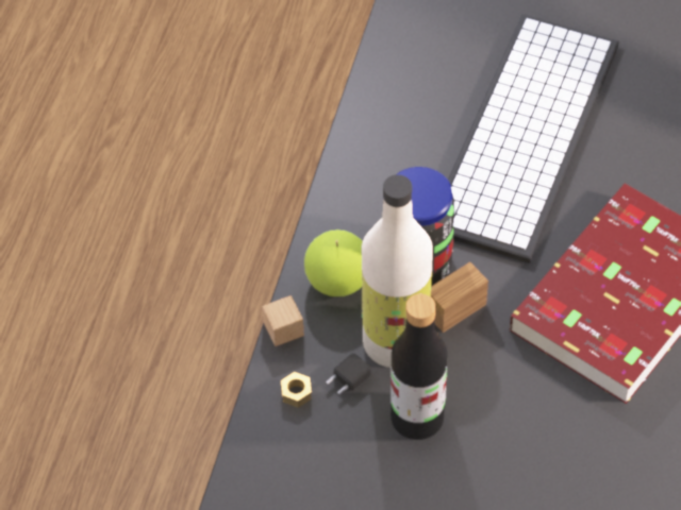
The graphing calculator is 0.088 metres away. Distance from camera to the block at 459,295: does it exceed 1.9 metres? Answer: yes
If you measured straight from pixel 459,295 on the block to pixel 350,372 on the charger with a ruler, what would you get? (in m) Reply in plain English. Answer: Straight-line distance, pixel 459,295 on the block to pixel 350,372 on the charger: 0.15 metres.
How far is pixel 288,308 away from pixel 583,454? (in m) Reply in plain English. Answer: The segment joining pixel 288,308 and pixel 583,454 has a length of 0.37 metres.
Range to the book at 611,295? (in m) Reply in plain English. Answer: The camera is separated from the book at 611,295 by 2.28 metres.
